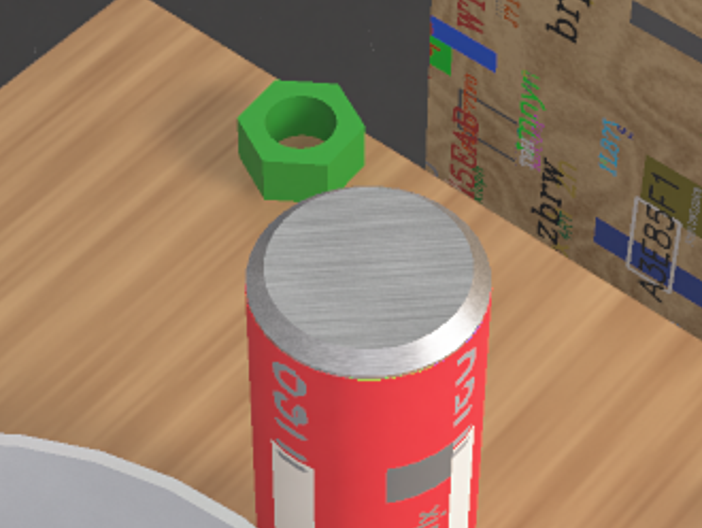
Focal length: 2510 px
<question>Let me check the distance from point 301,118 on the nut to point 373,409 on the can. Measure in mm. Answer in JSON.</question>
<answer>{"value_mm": 219}</answer>
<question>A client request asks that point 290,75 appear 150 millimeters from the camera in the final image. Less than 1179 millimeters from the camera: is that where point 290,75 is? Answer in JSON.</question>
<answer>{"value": false}</answer>
